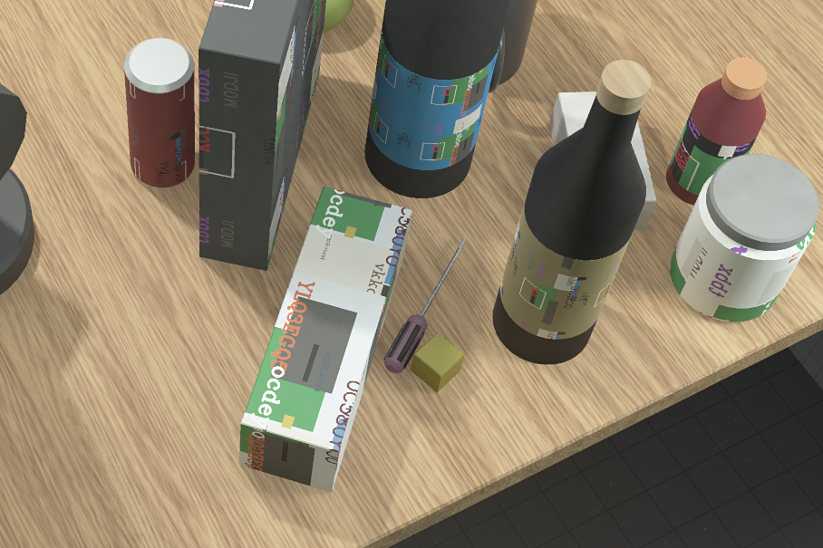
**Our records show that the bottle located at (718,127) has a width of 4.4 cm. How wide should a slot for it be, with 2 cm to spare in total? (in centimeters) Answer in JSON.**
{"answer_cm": 6.4}

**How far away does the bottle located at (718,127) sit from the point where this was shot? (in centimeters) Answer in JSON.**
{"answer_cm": 103.5}

